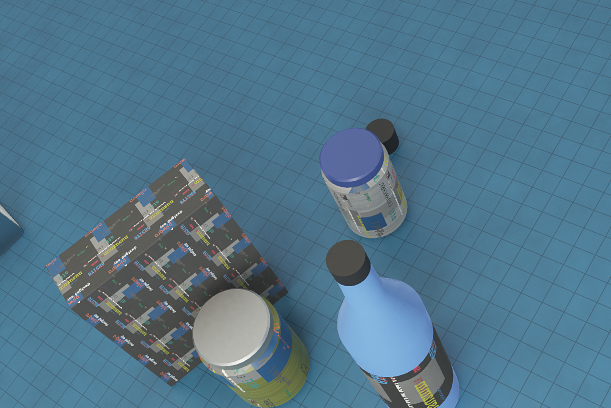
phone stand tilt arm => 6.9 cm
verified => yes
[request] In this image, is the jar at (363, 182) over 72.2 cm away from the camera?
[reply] Yes.
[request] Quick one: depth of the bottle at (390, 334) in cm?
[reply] 69
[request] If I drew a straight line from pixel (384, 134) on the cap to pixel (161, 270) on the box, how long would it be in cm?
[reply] 33.4
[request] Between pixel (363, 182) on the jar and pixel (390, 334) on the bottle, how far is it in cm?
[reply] 23.4
